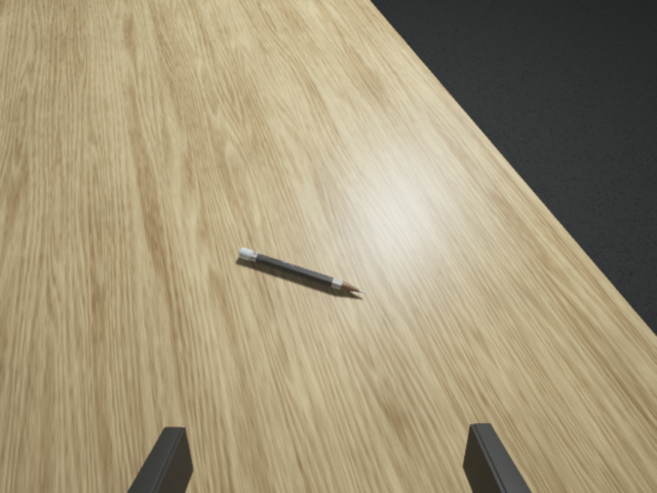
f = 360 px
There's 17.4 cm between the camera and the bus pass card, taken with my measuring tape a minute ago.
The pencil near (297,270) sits 24.2 cm from the camera.
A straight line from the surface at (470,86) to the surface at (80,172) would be 171.3 cm long.
